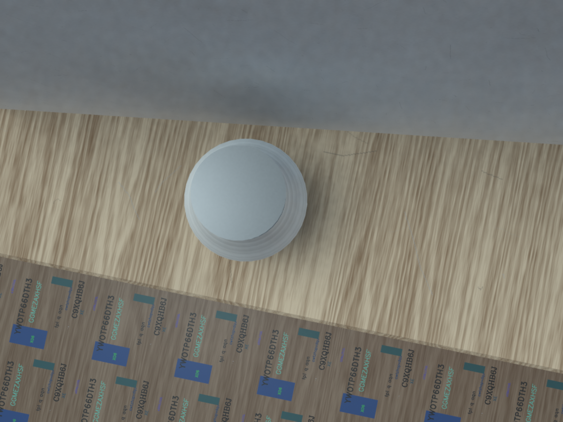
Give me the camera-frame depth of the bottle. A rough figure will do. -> ~19 centimeters
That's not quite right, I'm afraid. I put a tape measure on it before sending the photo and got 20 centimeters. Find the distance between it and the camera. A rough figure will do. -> 20 centimeters
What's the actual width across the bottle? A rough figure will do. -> ~5 centimeters
